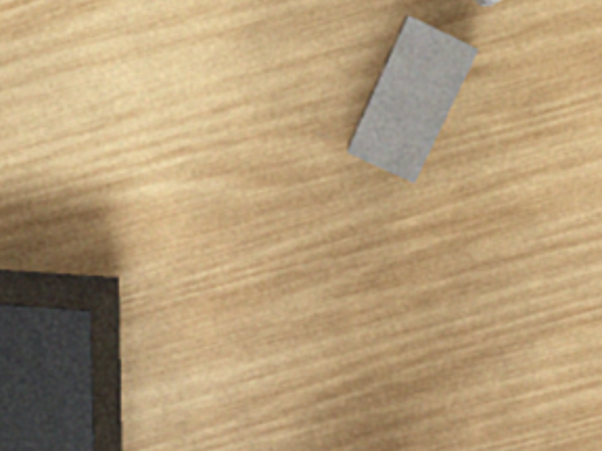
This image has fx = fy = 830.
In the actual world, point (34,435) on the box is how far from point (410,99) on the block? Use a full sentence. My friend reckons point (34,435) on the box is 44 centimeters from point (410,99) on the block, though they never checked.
A string stretched from point (34,435) on the box to point (410,99) on the block would measure 20.6 centimeters.
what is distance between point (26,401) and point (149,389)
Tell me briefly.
As the crow flies, point (26,401) to point (149,389) is 6.1 centimeters.
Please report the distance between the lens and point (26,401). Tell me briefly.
The depth of point (26,401) is 34.3 centimeters.
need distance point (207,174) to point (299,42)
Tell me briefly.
Between point (207,174) and point (299,42), the distance is 6.7 centimeters.
